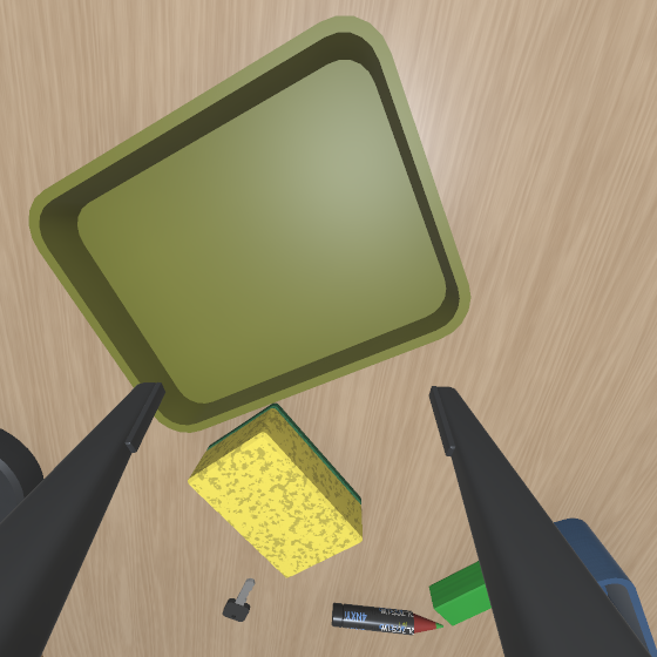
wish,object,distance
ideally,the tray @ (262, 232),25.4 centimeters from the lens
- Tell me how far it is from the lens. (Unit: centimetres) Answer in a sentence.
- The depth of the tray @ (262, 232) is 18.9 centimeters.
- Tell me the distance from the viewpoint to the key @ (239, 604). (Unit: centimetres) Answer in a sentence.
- The depth of the key @ (239, 604) is 29.2 centimeters.
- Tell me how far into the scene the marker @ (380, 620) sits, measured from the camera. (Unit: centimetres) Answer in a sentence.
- The distance from the camera to the marker @ (380, 620) is 27.3 centimeters.
